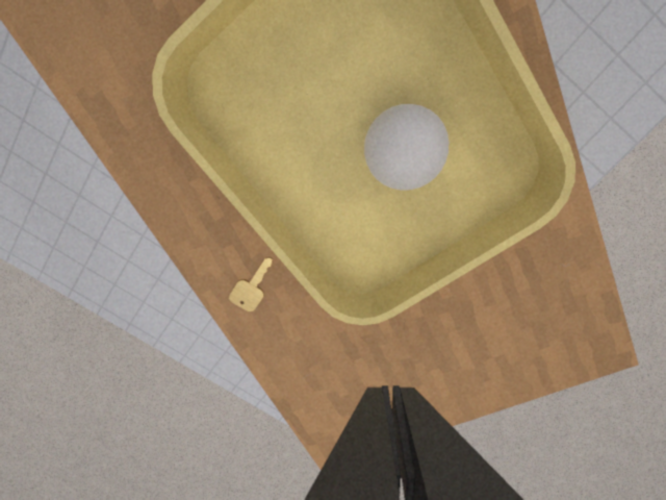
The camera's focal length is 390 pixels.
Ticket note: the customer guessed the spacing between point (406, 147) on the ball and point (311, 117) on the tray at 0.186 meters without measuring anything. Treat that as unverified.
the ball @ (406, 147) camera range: 0.239 meters
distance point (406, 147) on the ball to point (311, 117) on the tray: 0.086 meters
